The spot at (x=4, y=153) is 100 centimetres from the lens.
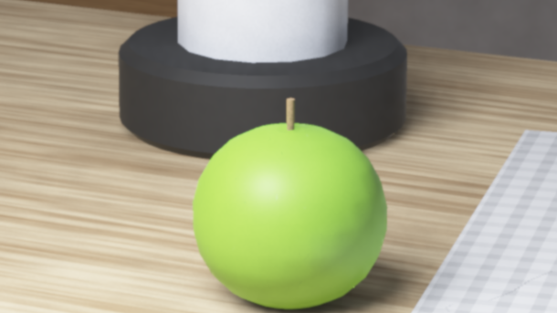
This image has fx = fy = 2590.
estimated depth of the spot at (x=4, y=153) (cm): 100
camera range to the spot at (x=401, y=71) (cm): 101.6
